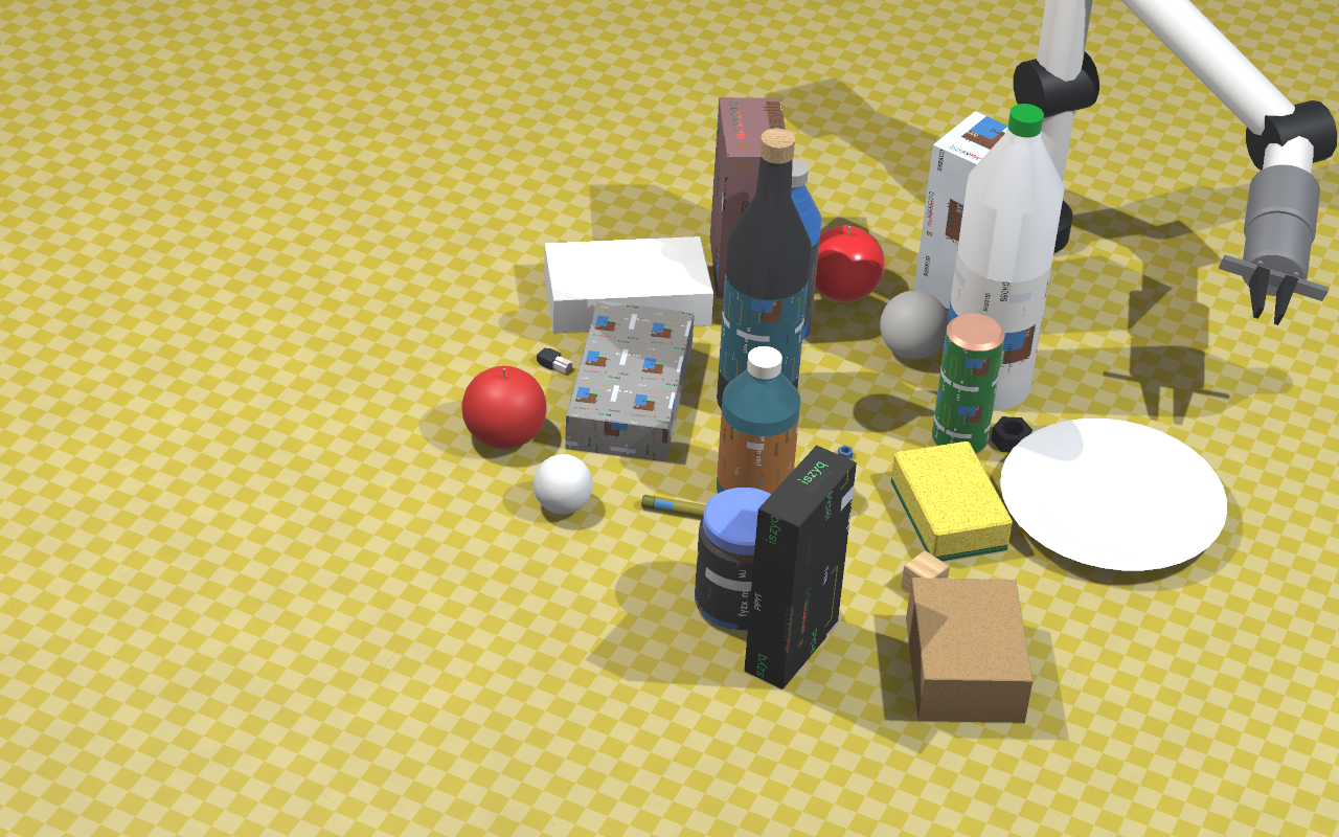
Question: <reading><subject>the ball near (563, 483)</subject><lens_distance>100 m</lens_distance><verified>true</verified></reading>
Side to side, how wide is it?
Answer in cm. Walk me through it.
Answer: 100 m can't be right, so I'll go by the picture.
Distance from the camera ~ 239.1 cm
Edge pixels: (534, 483), (592, 483)
Size in pixels = 592 - 534 = 58 px
Focal length ~ 2680 px
Actual size = distance from the camera * size in pixels / focal length = 239.1 * 58 / 2680 = 5.2 cm
